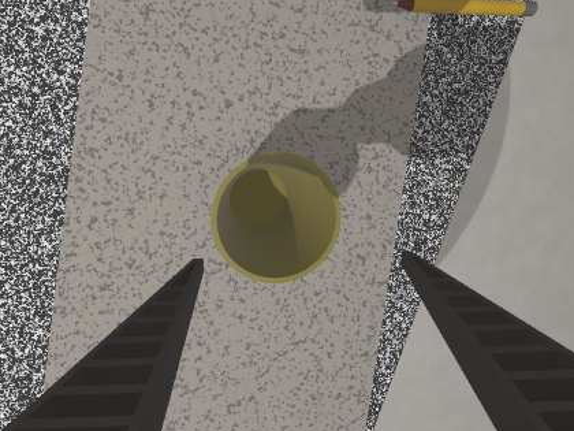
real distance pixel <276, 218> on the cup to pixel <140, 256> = 0.106m
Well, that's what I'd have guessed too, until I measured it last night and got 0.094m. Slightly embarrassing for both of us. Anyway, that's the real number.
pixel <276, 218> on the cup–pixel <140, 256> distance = 0.094m
